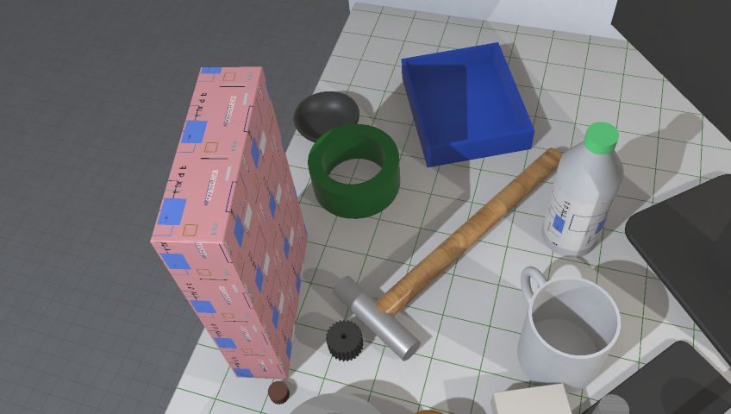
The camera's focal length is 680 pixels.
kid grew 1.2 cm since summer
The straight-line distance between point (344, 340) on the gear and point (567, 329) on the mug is 24 cm.
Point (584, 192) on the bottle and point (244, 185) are 34 cm apart.
